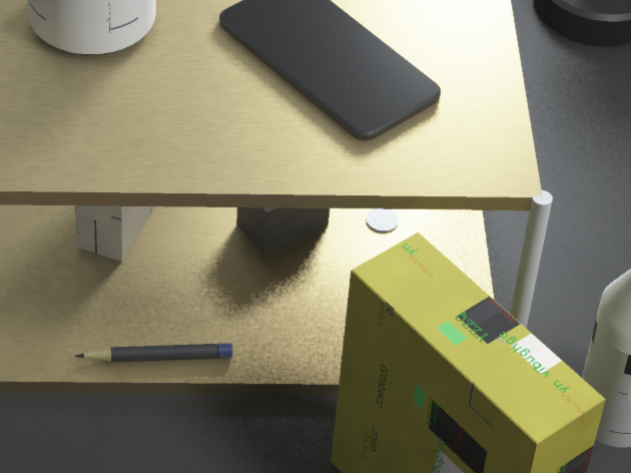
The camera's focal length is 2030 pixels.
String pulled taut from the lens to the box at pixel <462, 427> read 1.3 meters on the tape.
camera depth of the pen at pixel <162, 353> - 1.51 meters.
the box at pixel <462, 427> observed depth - 1.3 meters.
